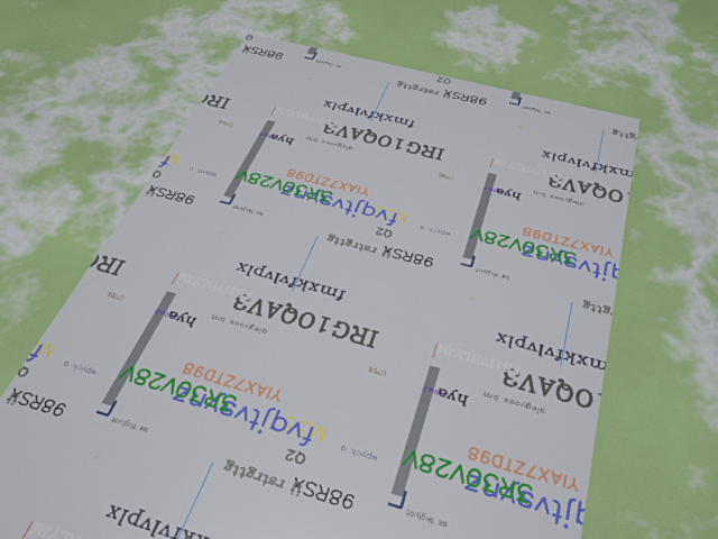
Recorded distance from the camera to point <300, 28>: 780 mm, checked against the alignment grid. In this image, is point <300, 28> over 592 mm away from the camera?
Yes
